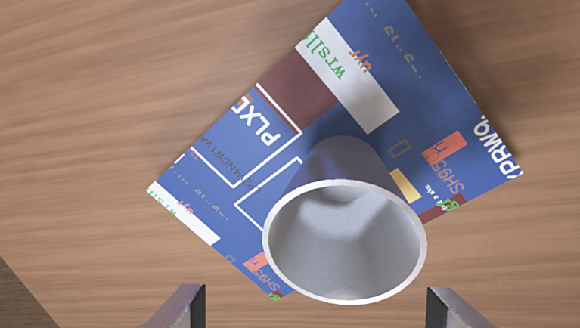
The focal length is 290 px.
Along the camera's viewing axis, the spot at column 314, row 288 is 16.7 cm out.
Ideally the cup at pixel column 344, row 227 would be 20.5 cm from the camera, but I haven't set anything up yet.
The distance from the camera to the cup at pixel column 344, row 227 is 20.4 cm.
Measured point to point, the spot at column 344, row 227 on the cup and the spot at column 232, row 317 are 22.7 cm apart.
